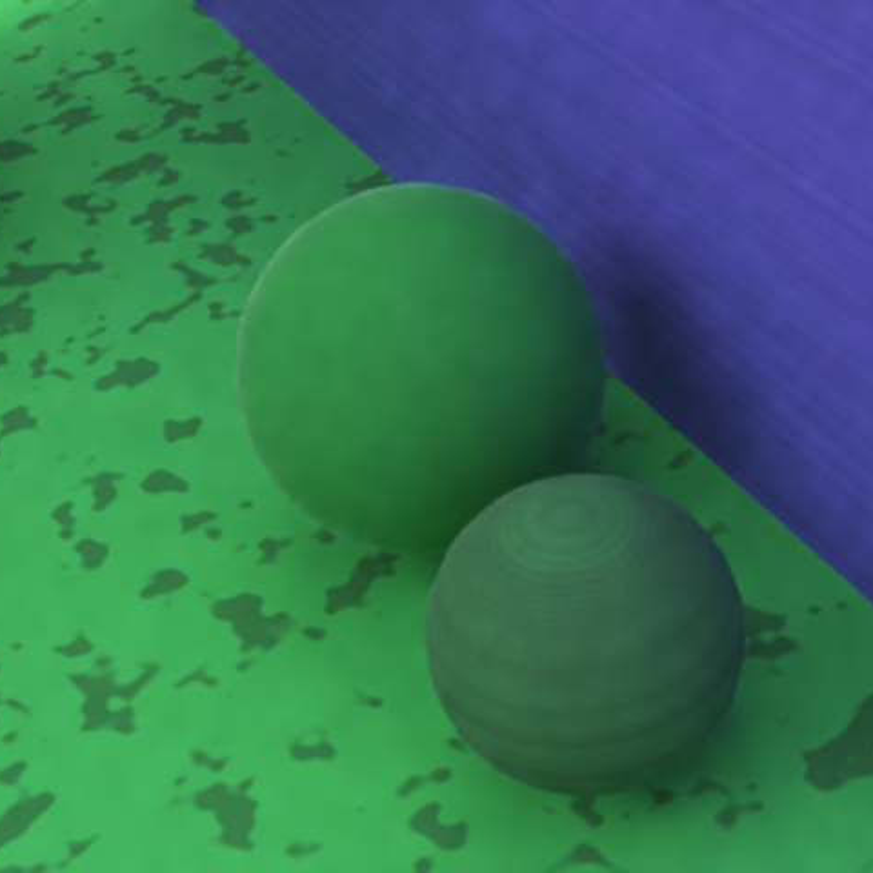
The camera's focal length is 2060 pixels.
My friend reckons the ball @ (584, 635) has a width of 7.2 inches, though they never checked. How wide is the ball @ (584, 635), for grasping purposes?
1.6 inches
